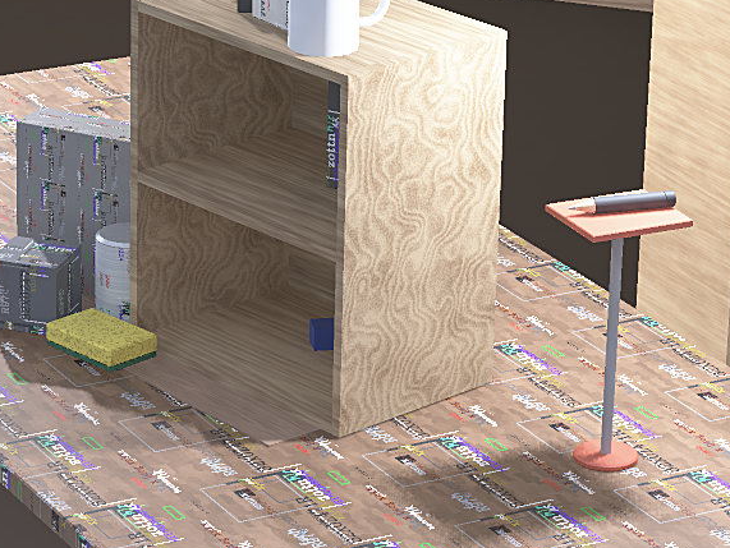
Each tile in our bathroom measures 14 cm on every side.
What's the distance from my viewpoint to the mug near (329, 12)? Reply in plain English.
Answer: It's 395 cm away.
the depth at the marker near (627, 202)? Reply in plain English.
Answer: Close to 392 cm.
